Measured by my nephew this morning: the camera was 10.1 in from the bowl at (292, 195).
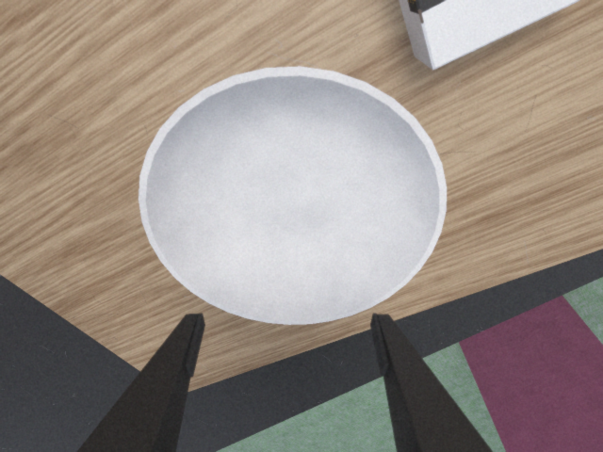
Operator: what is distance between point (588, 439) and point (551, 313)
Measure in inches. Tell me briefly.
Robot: The Euclidean distance from point (588, 439) to point (551, 313) measures 22.6 in.
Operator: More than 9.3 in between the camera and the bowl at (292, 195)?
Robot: yes
